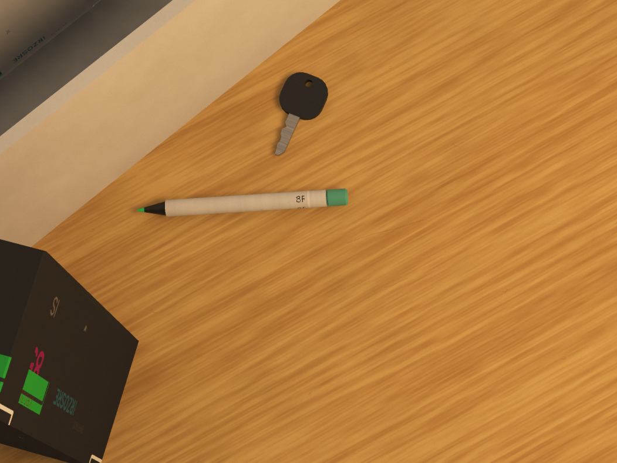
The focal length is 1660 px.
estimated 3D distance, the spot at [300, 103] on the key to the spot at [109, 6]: 119 mm
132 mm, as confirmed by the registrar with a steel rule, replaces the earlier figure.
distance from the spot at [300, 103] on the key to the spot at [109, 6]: 132 mm
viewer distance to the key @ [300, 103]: 966 mm
